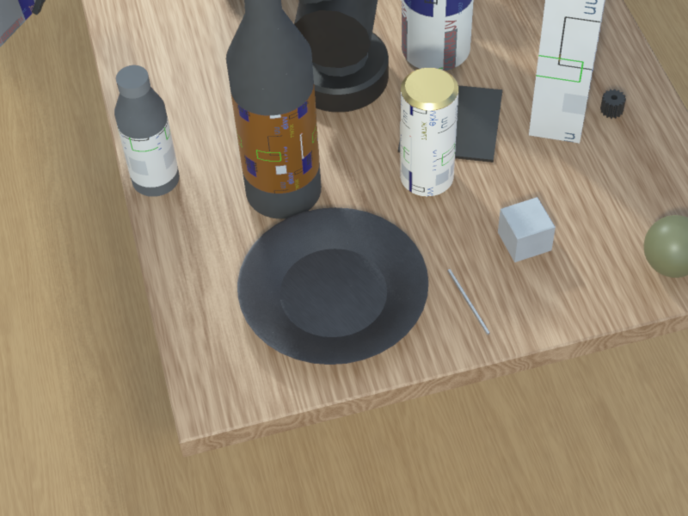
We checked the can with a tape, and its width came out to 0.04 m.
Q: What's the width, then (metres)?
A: 0.04 m
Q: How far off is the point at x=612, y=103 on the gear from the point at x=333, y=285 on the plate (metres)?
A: 0.27 m
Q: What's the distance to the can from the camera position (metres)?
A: 0.94 m from the camera.
